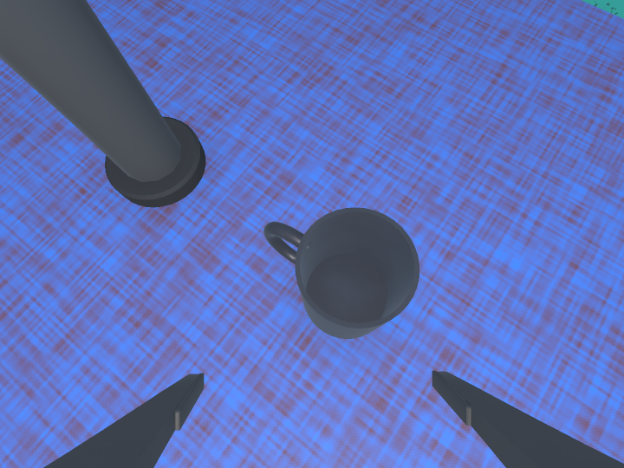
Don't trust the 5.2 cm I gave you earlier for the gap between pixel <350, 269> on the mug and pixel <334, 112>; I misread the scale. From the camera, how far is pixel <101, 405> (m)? That's 0.287 m.
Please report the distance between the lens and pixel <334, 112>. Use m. 0.374 m.
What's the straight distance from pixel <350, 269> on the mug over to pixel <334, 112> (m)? Straight line: 0.167 m.
